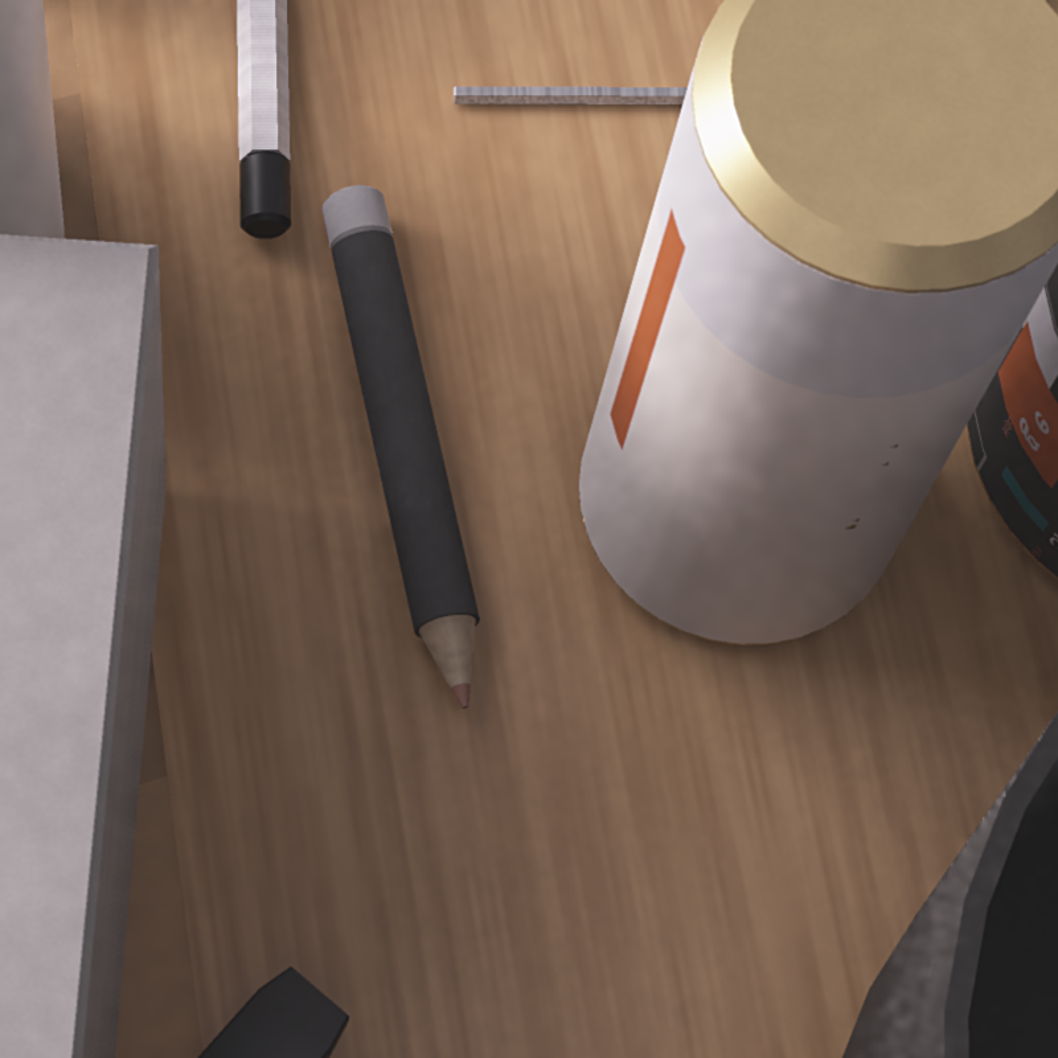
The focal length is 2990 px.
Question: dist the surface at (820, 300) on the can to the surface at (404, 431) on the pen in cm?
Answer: 12.5 cm

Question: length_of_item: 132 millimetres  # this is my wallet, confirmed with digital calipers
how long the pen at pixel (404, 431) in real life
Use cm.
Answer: 9.4 cm

